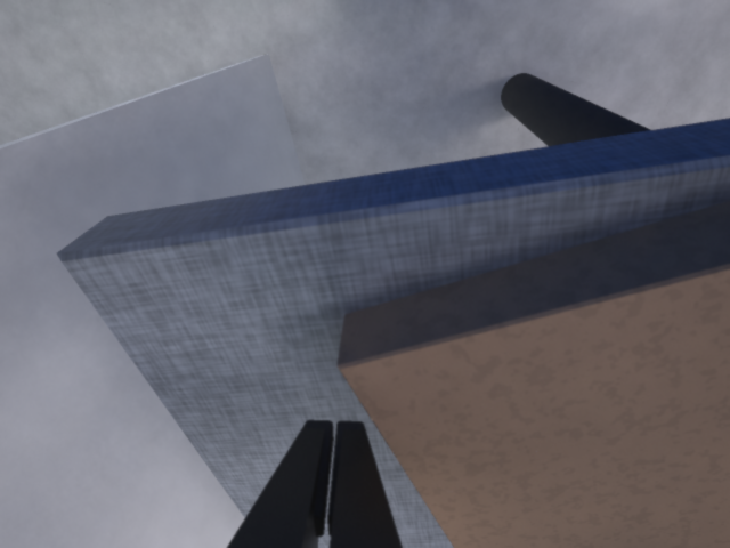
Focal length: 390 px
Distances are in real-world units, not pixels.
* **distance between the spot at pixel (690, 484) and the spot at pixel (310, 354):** 12.9 cm
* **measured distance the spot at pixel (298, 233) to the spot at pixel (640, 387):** 9.9 cm
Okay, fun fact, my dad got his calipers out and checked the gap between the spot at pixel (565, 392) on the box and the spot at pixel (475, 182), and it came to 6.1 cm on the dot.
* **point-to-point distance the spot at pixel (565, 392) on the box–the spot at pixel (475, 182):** 6.1 cm
